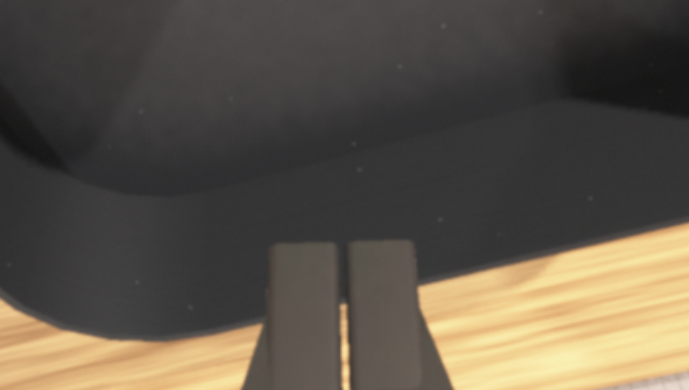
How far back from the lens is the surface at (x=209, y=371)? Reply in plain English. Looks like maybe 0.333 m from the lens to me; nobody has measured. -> The depth is 0.372 m.
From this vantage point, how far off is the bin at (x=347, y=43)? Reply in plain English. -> Its depth is about 0.253 m.
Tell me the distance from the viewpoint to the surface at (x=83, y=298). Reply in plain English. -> The surface at (x=83, y=298) sits about 0.262 m away.
